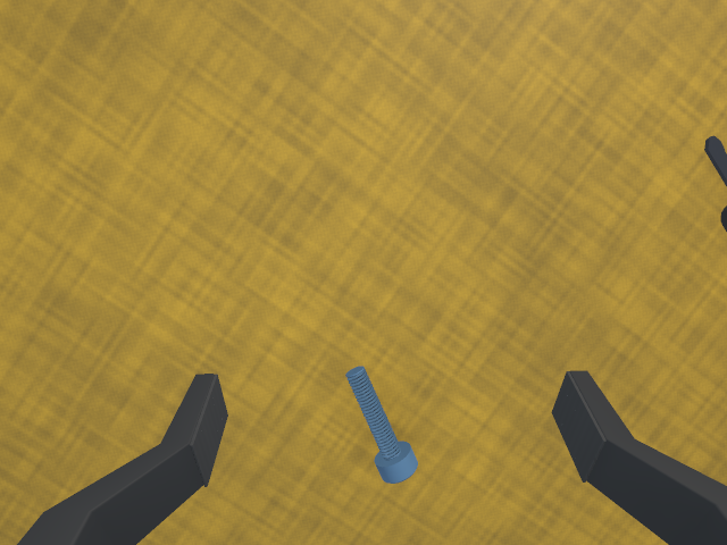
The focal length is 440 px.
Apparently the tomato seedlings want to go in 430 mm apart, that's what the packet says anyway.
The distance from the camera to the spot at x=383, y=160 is 166 mm.
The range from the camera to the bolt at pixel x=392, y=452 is 166 mm.
